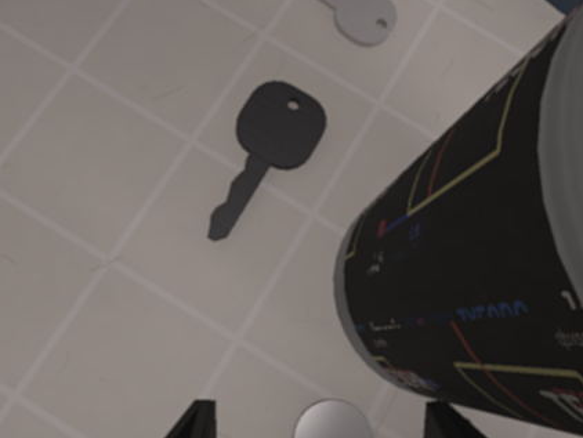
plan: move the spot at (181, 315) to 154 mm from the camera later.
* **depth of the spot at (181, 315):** 160 mm.
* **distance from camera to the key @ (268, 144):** 171 mm.
